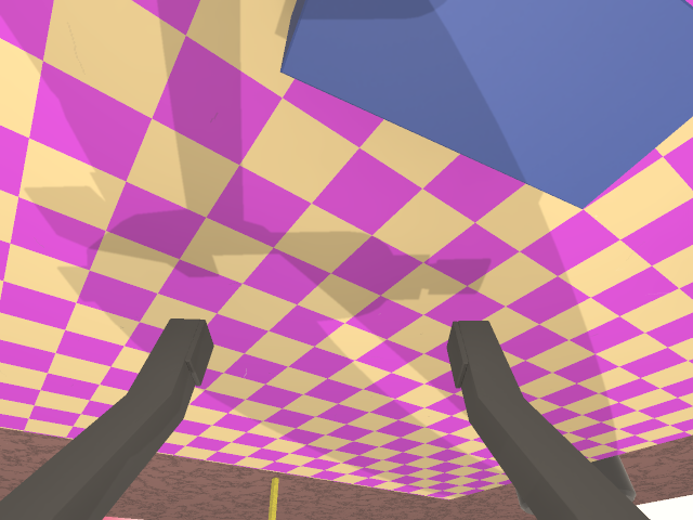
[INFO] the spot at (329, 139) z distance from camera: 4 inches.
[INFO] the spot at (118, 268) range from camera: 5 inches.
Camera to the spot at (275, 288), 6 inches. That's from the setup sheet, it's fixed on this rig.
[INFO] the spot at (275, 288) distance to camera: 6 inches.
